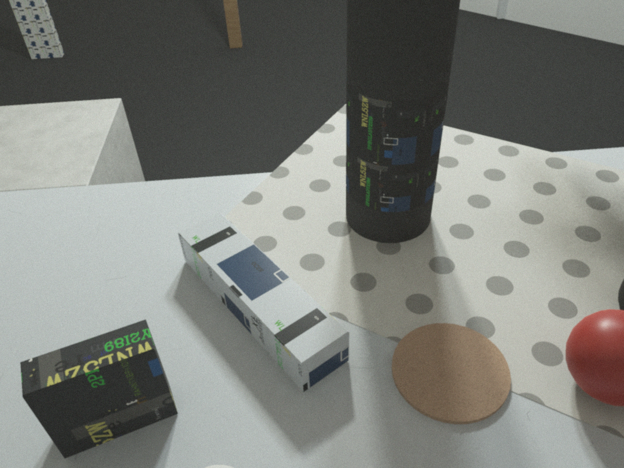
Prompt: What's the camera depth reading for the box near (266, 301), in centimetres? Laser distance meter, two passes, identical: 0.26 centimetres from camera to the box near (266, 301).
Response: About 45.1 centimetres, going by the photo. Is 0.26 centimetres a typo?

